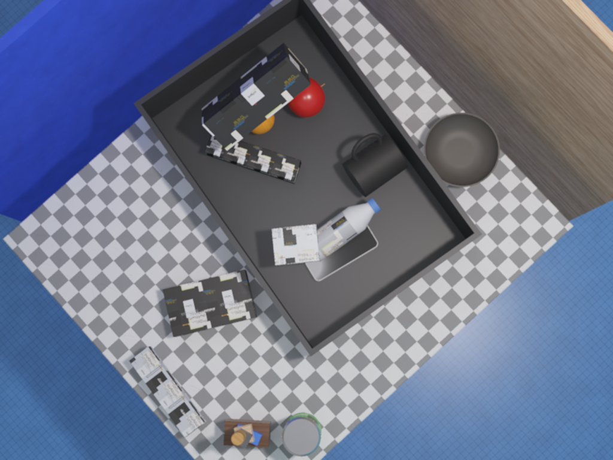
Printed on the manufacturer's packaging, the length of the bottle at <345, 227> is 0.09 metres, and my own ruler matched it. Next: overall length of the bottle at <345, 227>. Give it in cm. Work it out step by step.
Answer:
Real size ≈ 9.0 cm, as given
So the length is 9.0 cm.
